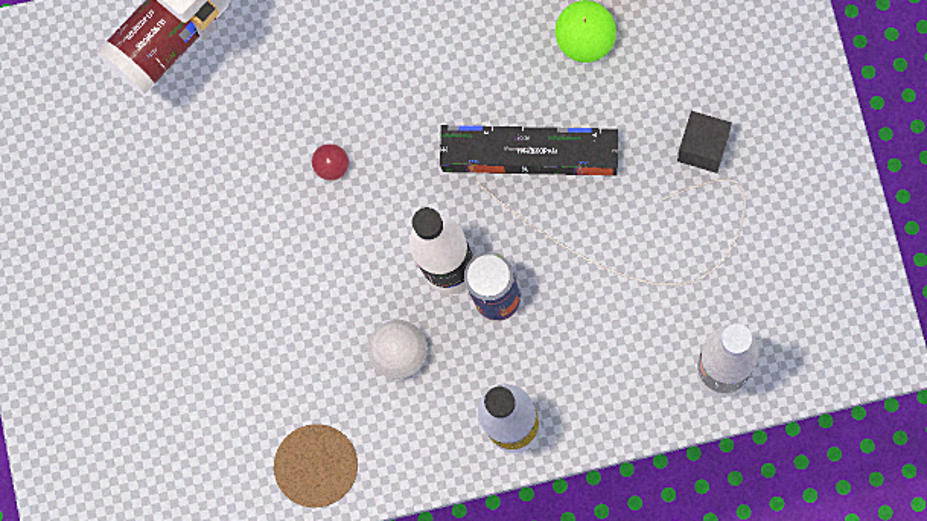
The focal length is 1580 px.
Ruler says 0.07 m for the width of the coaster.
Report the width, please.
0.07 m

